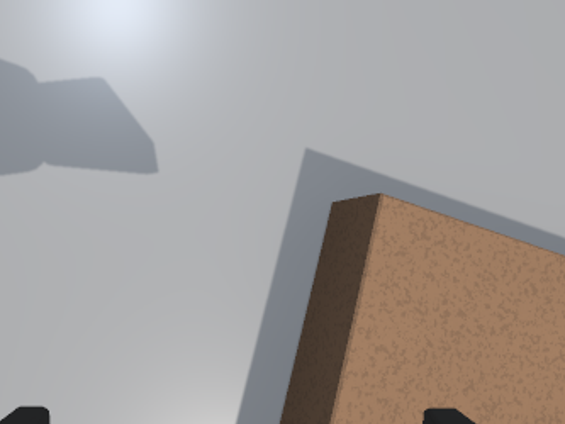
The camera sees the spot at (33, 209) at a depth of 175 mm.
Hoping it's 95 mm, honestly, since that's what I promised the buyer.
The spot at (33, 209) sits 175 mm from the camera.
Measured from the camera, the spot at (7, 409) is 170 mm away.
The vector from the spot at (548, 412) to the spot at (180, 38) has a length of 170 mm.
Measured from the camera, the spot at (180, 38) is 196 mm away.
